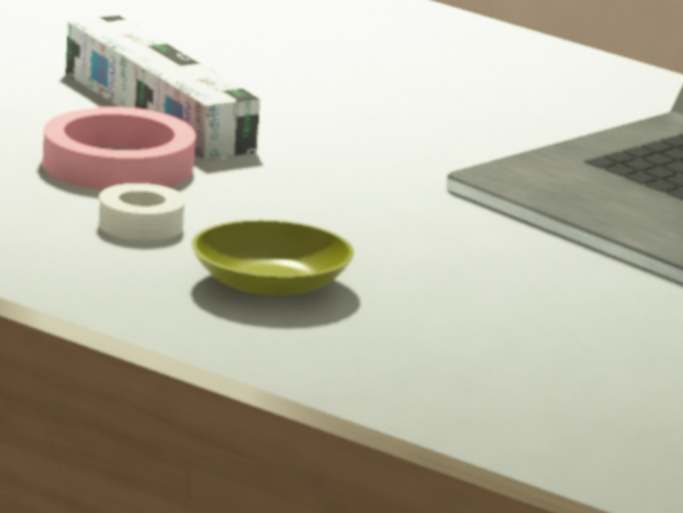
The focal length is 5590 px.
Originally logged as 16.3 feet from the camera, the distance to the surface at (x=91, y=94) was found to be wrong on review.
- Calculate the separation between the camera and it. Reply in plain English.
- The distance from the camera to the surface at (x=91, y=94) is 12.9 feet.
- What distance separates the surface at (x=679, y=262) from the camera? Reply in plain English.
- The camera depth at the surface at (x=679, y=262) is 12 feet.
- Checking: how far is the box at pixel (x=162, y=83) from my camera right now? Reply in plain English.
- The depth of the box at pixel (x=162, y=83) is 12.7 feet.
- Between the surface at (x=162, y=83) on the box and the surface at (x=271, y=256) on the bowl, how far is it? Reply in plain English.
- From the surface at (x=271, y=256) on the bowl to the surface at (x=162, y=83) on the box it is 0.9 feet.
